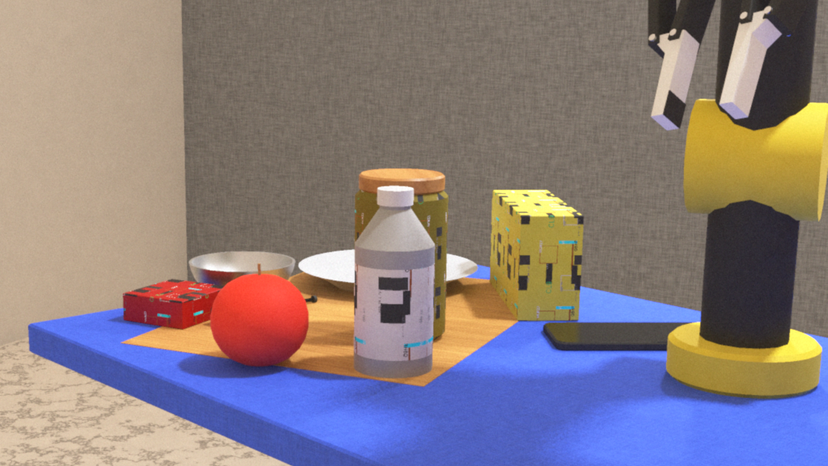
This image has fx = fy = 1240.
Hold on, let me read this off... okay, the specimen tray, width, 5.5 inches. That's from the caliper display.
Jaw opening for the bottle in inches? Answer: 2.6
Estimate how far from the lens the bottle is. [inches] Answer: 39.8
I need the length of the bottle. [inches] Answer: 6.2
